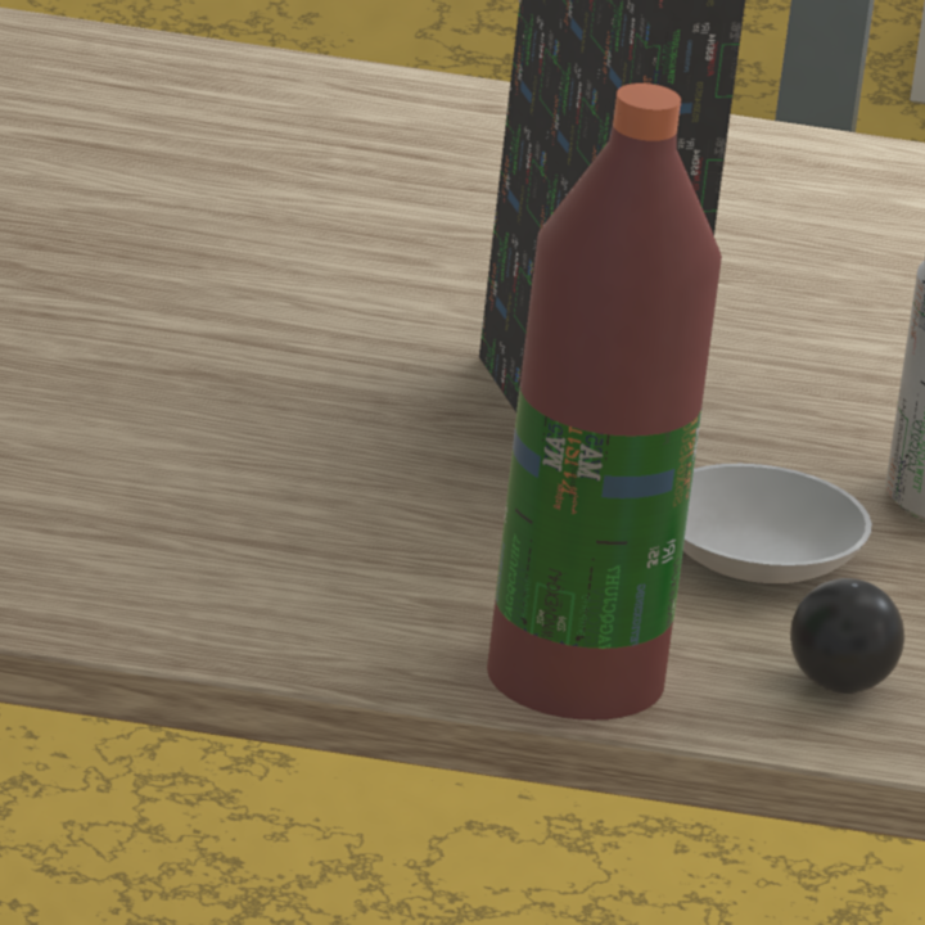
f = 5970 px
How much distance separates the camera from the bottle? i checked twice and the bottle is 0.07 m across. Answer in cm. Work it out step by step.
Real size = 7.0 cm, as given
Edges: (519, 389), (701, 413)
Apparent size = √((701 - 519)² + (413 - 389)²) = 184 px
Distance from the camera = focal length · real size / apparent size = 5970 · 7.0 / 184 = 227.1 cm
